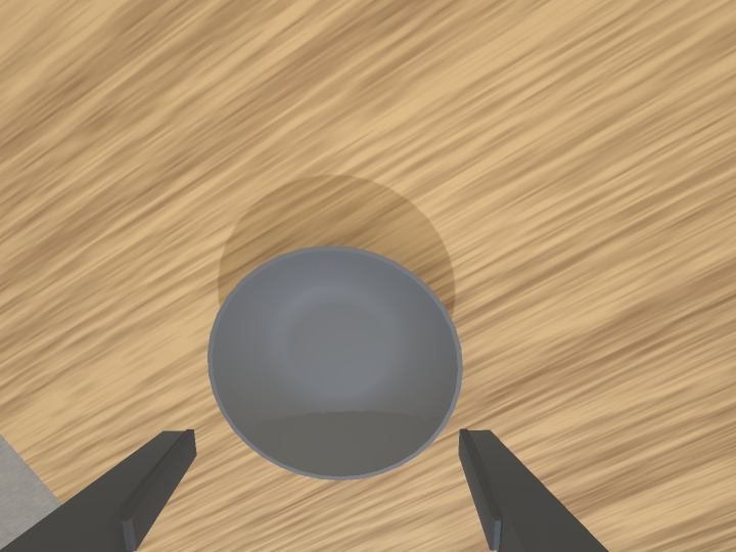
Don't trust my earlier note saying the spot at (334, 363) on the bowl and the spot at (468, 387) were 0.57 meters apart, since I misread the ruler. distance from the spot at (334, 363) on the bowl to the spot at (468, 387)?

0.094 meters

